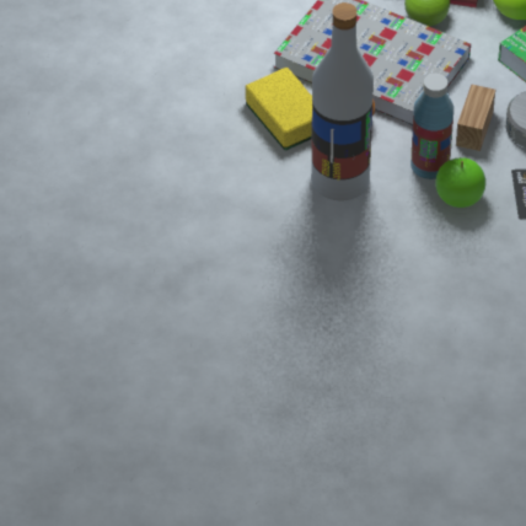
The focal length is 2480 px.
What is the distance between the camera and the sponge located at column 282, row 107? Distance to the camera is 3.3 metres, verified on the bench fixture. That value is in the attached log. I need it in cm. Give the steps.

Depth ≈ 330.0 cm (your figure)
No estimate is needed, so the answer is 330.0 cm.
